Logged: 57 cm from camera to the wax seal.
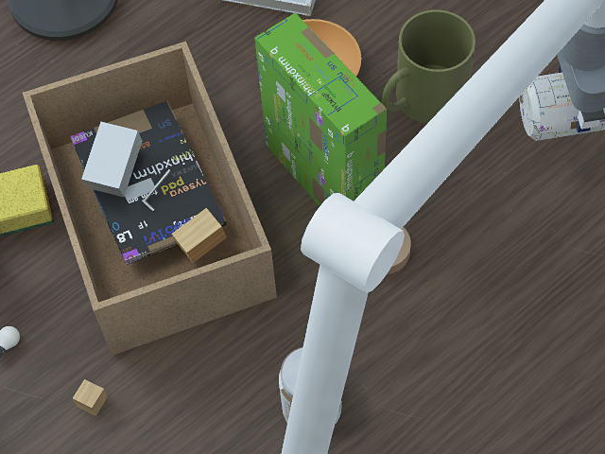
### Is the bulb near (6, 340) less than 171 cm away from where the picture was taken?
Yes

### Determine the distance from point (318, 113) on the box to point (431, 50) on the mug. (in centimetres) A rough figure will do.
Looks like 30 cm.

